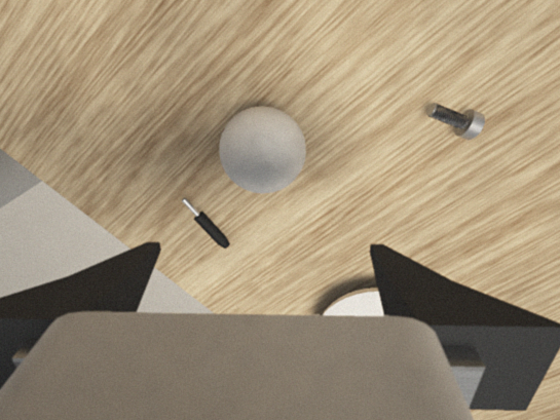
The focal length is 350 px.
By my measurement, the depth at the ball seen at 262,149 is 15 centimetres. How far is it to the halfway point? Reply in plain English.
It works out to 7.5 centimetres.
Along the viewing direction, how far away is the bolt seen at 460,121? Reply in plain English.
17.1 centimetres.
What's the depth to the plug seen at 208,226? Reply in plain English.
Depth: 21.2 centimetres.
